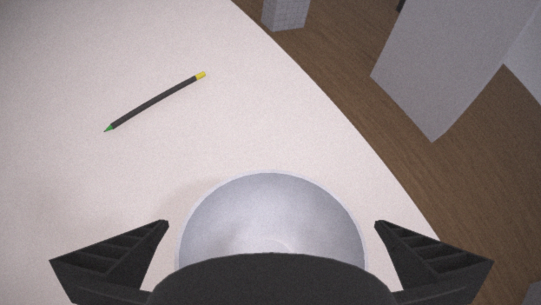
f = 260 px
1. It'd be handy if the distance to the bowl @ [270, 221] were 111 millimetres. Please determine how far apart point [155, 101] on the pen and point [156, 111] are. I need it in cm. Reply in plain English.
The Euclidean distance from point [155, 101] on the pen to point [156, 111] measures 1.3 cm.
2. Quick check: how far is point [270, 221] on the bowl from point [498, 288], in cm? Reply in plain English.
A string stretched from point [270, 221] on the bowl to point [498, 288] would measure 152.3 cm.
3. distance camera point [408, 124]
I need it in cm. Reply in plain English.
The depth of point [408, 124] is 137.6 cm.
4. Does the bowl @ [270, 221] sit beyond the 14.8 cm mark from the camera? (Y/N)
Y
